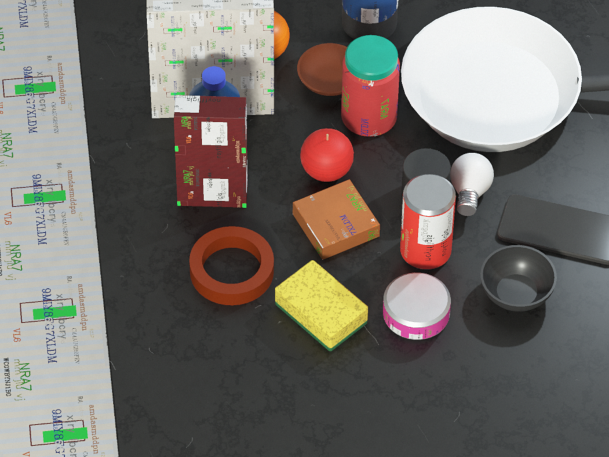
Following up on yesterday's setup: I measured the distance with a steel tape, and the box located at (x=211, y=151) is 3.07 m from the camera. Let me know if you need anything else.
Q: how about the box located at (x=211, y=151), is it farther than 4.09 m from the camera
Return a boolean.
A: False
